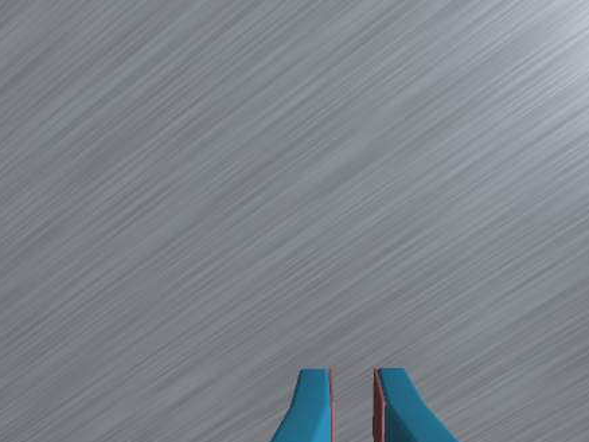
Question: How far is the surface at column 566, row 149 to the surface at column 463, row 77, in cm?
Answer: 3.5 centimetres

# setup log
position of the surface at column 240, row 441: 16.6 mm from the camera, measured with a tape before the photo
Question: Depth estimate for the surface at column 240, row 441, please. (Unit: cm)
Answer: It looks closer to 16.6 centimetres, so I'd double-check that 16.6 mm.

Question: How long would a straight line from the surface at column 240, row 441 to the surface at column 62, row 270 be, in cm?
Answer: 7.5 centimetres

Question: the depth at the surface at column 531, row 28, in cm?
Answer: 13.7 centimetres

